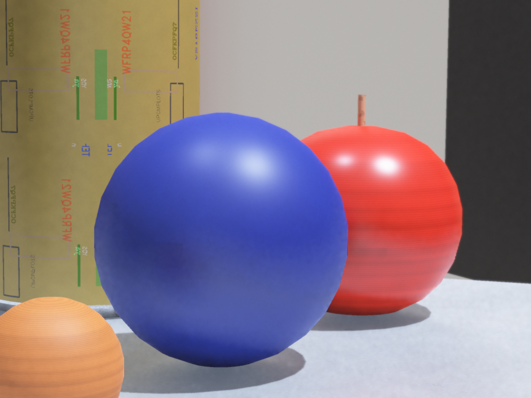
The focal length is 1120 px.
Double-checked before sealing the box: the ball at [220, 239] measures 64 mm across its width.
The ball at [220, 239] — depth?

264 mm

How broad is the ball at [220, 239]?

64 mm

